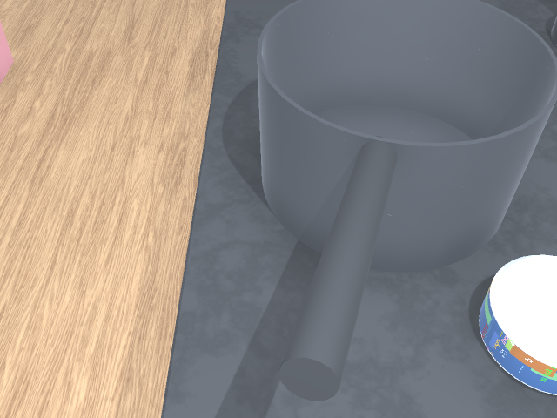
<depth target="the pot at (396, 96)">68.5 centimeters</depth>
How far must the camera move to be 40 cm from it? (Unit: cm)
It works out to 28.5 cm.
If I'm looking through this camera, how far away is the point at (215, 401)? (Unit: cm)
The distance between the lens and the point at (215, 401) is 44.4 cm.
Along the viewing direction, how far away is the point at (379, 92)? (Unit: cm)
The camera is separated from the point at (379, 92) by 68.5 cm.
